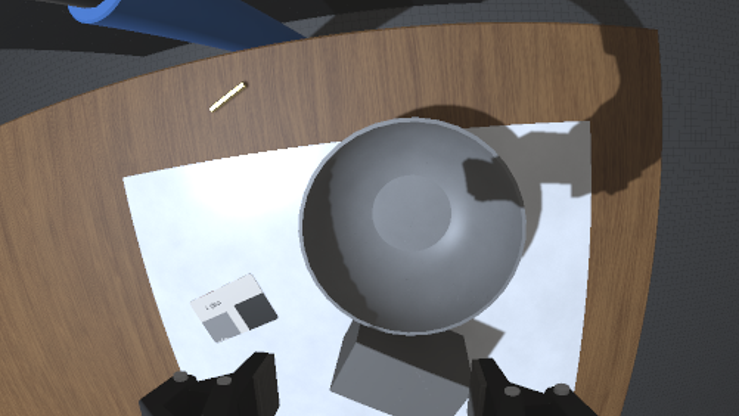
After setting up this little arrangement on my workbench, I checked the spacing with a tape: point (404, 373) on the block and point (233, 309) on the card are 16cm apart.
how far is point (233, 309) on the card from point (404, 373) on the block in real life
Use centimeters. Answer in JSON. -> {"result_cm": 16}
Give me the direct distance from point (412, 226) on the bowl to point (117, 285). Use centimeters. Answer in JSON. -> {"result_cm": 27.9}
